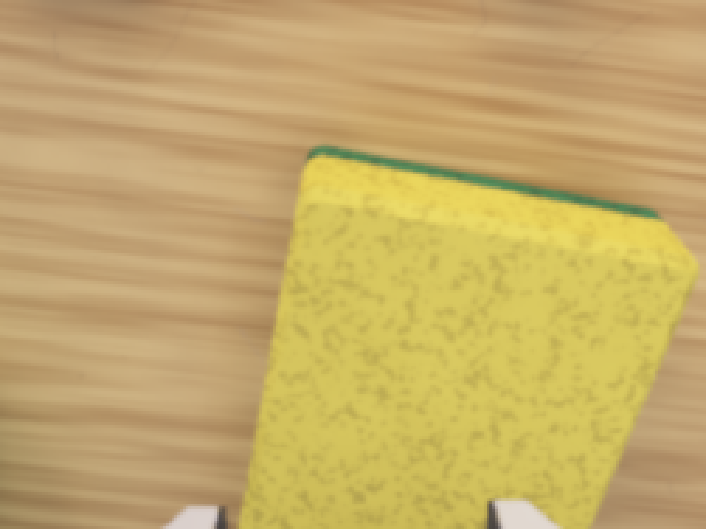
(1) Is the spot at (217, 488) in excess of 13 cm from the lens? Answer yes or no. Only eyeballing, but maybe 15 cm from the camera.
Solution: Yes.
